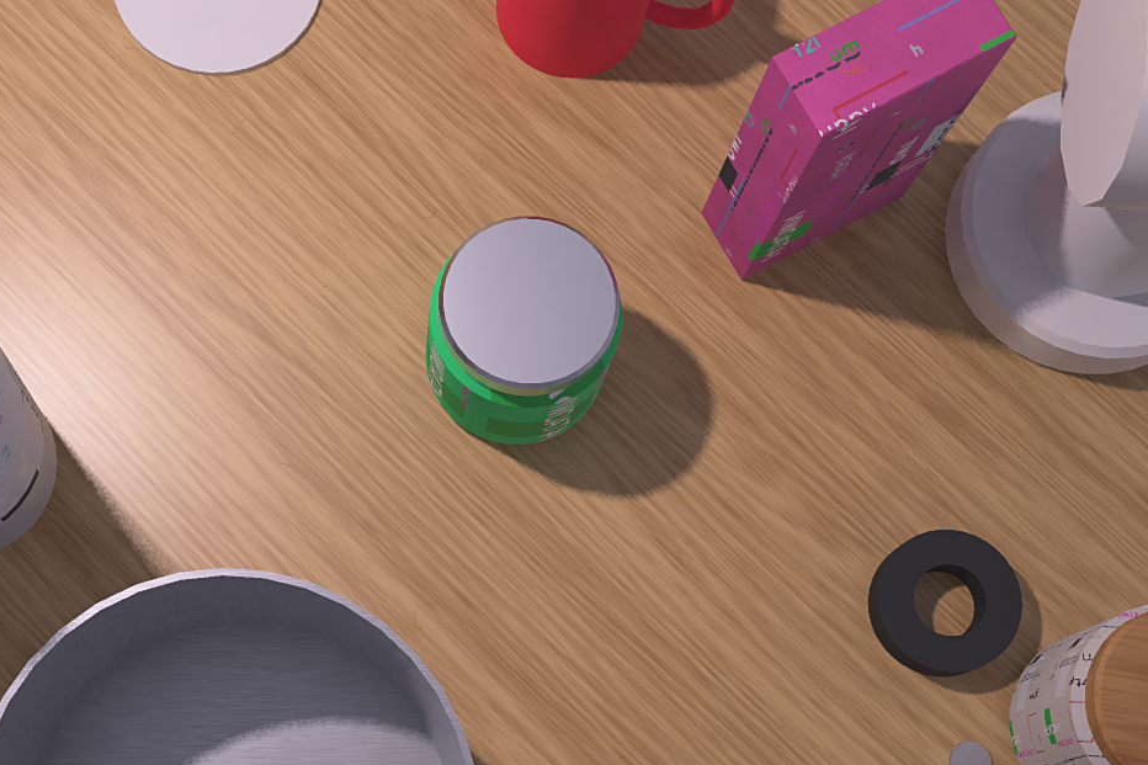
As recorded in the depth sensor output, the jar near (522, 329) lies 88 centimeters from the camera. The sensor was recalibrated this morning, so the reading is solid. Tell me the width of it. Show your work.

Depth = 88.0 cm (given)
Edges: (431, 300), (611, 359)
Size in pixels = √((611 - 431)² + (359 - 300)²) = 189 px
Focal length ≈ 2070 px
True size = depth × size in pixels / focal length = 88.0 × 189 / 2070 = 8.0 cm
